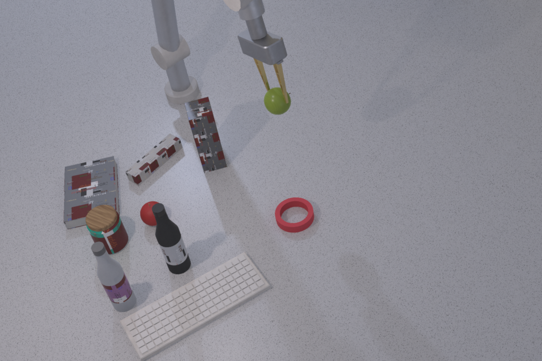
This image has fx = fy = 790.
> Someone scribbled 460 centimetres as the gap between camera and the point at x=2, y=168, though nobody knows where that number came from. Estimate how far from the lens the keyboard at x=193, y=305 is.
Looks like 193 centimetres.
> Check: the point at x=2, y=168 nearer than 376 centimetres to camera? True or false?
True.
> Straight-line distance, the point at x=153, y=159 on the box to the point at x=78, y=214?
Straight line: 27 centimetres.
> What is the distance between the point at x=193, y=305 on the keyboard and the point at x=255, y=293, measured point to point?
Somewhere around 15 centimetres.
